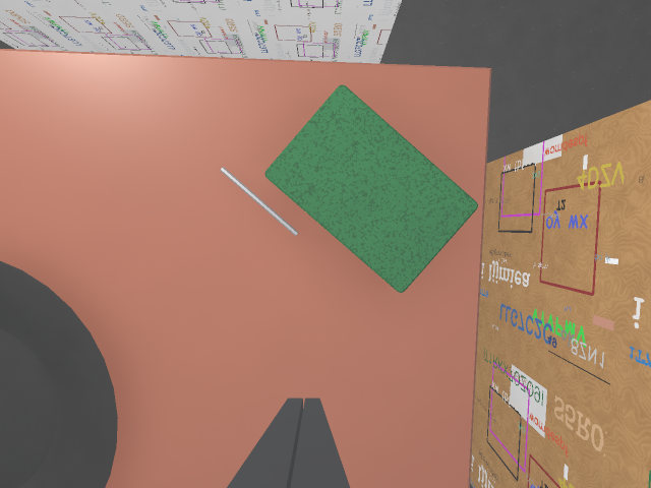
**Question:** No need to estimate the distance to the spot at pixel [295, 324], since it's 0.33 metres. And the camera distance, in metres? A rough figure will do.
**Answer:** The camera is 0.33 metres from the spot at pixel [295, 324].

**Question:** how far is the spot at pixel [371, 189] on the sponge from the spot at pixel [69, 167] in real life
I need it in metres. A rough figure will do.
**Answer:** 0.24 metres

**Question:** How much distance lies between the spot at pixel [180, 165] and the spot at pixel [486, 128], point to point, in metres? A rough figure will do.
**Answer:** 0.25 metres

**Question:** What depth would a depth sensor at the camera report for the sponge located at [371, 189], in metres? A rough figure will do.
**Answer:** 0.29 metres.

